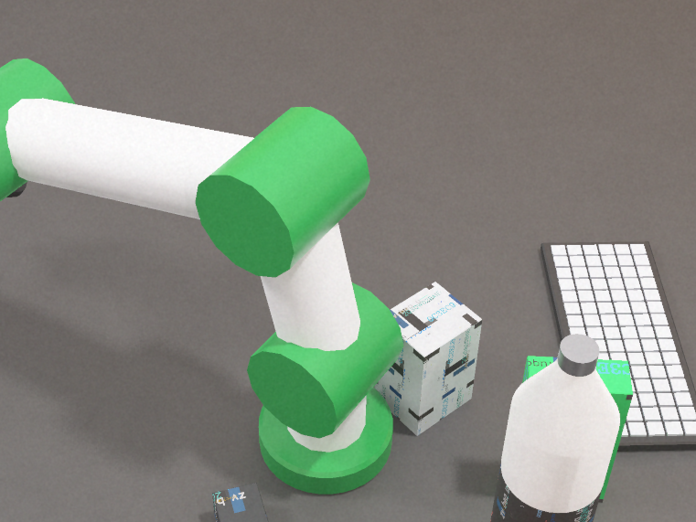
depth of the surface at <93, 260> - 1.424 meters
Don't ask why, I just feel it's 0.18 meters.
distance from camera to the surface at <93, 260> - 1.424 meters
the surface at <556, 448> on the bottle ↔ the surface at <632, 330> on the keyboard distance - 0.425 meters
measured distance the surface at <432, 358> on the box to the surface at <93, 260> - 0.469 meters
